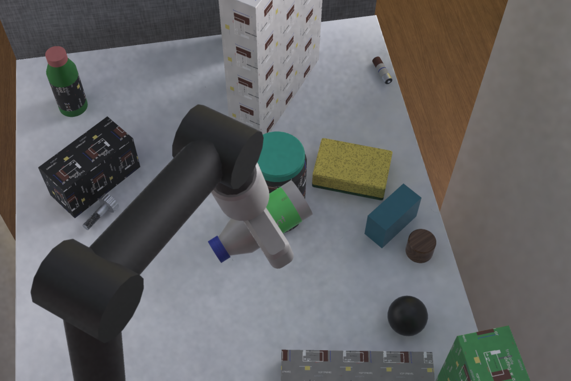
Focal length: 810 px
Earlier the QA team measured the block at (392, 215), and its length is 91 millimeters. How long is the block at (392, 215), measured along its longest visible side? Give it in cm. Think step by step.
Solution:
Physical span ≈ 9.1 cm, as given
So the length is 9.1 cm.
